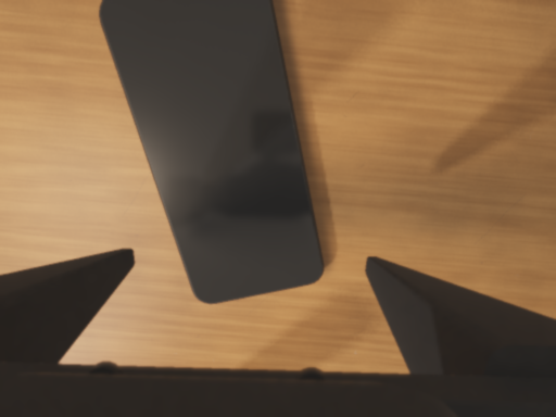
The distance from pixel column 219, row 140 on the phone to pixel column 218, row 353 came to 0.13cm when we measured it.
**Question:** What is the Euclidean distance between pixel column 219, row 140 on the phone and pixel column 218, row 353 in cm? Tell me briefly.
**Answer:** That 0.13cm doesn't fit this picture. I'd estimate 13.2cm.

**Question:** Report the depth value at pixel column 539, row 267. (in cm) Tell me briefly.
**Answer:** 15.8cm or so.

